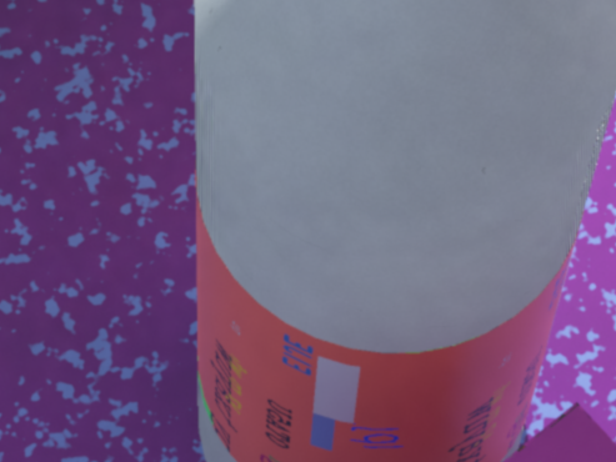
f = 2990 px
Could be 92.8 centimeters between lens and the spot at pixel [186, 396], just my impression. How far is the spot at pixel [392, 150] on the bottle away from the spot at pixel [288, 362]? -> I'd say 11.3 centimeters.
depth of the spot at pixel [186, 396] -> It's roughly 81.4 centimeters from the lens.
